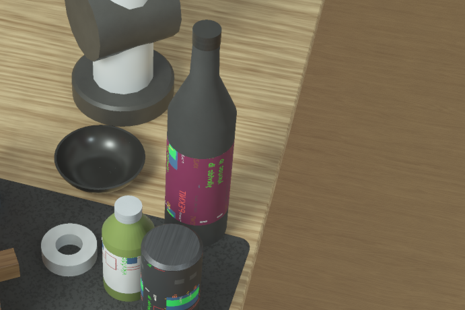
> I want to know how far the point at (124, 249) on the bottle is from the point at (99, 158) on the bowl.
Approximately 0.24 m.
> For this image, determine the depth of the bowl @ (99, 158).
The bowl @ (99, 158) sits about 1.48 m away.
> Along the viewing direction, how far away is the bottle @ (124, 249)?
Roughly 1.27 m.
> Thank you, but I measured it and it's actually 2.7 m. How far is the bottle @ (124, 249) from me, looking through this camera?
The depth is 2.7 m.
